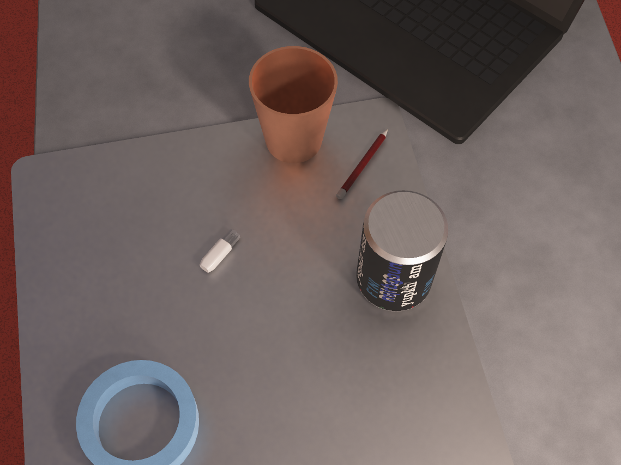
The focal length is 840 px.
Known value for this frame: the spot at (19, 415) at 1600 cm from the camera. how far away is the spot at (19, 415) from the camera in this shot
I think there's been a mix-up: it looks like 1553mm, not 1600 cm.
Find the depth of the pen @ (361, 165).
881mm
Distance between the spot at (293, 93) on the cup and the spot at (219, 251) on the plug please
190mm
